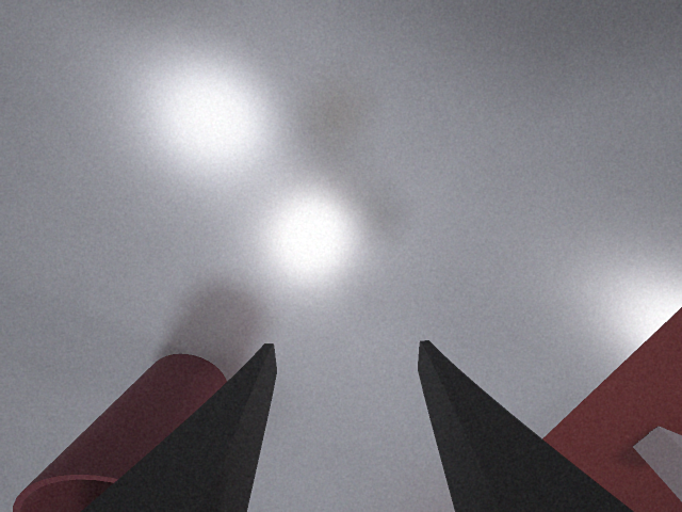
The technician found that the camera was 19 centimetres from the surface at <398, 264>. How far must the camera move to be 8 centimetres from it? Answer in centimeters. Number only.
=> 11
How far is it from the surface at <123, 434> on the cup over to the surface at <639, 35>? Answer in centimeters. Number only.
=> 30
